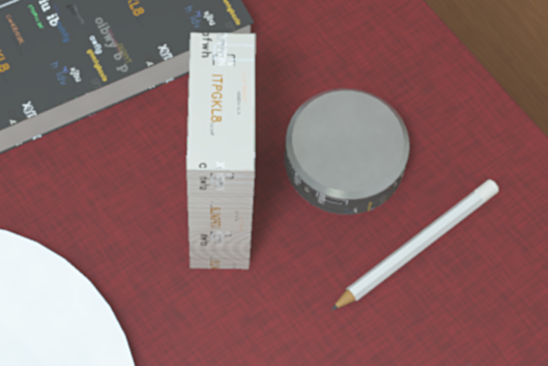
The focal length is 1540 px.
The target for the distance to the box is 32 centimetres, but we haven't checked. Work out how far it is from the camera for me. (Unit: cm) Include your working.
True span: about 3.9 cm
Edge pixels: (188, 150), (254, 150)
Apparent span = 254 - 188 = 66 px
Depth = focal length * true span / apparent span = 1540 * 3.9 / 66 = 91.0 cm
